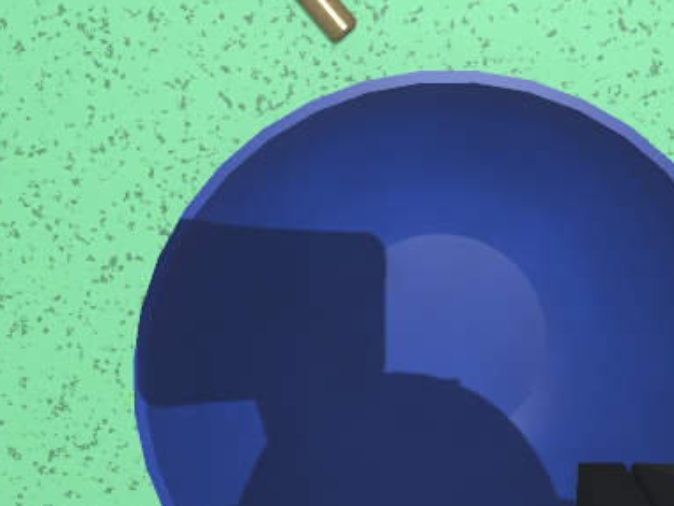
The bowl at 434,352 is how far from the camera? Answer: about 318 mm
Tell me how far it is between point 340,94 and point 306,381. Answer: about 102 mm
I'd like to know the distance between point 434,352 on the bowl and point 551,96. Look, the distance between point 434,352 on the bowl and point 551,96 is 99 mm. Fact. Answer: 99 mm
